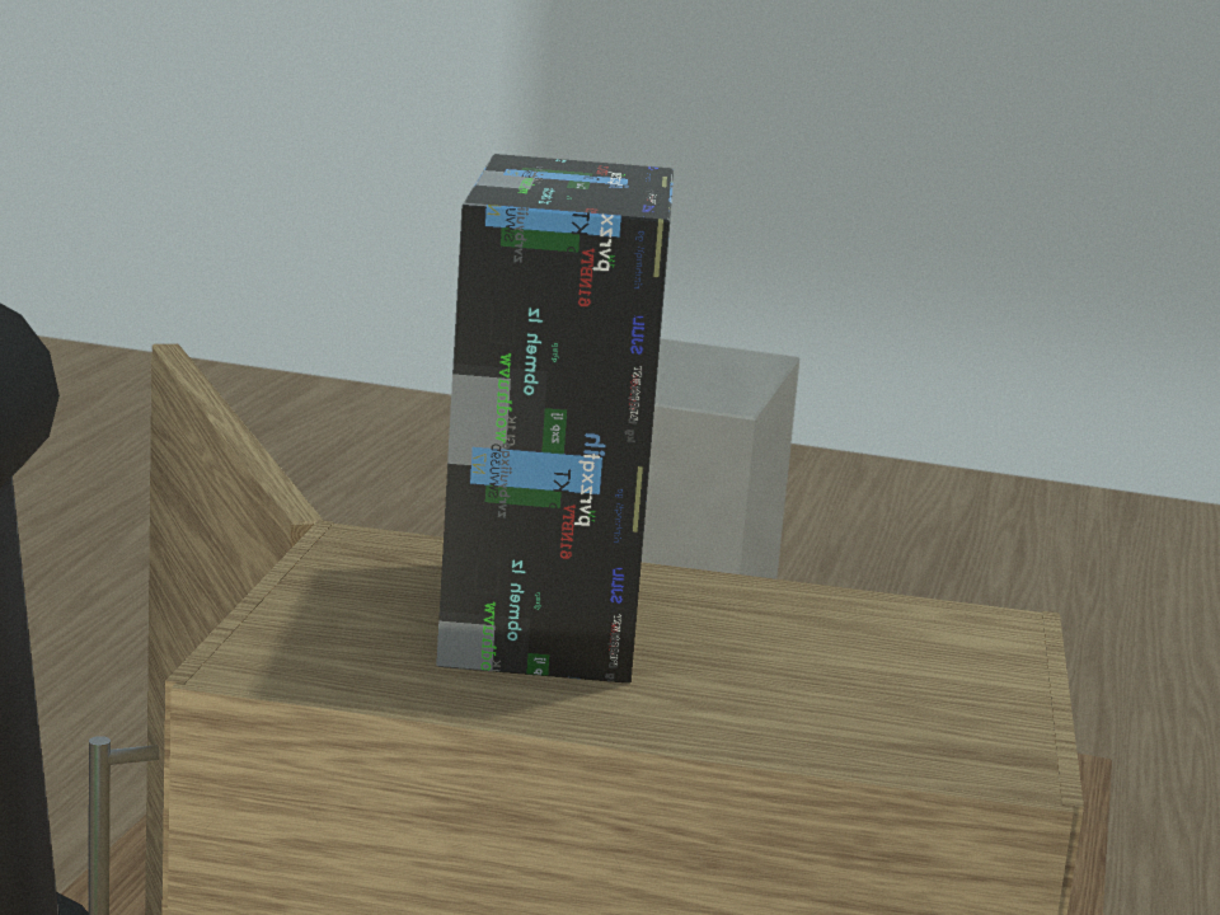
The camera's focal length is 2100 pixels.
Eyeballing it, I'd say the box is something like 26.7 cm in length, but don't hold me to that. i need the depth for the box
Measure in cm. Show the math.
Real size: about 17.7 cm
Edges: (527, 673), (570, 160)
Apparent size = sqrt((570 - 527)^2 + (673 - 160)^2) = 515 px
Depth = focal length * real size / apparent size = 2100 * 17.7 / 515 = 72.2 cm
